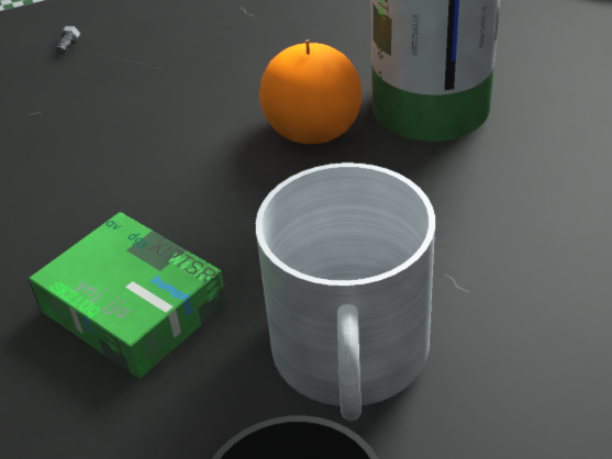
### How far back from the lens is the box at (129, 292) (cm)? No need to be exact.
54 centimetres

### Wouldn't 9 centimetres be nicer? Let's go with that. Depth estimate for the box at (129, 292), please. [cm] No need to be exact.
54 centimetres

